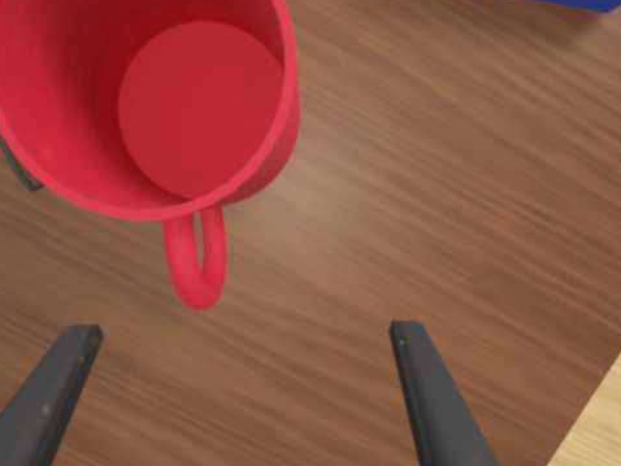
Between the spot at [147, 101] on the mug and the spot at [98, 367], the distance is 133 mm.
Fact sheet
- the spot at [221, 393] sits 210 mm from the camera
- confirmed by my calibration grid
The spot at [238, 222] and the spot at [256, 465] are 125 mm apart.
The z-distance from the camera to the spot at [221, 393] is 210 mm.
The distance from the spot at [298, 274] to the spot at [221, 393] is 72 mm.
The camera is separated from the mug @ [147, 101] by 190 mm.
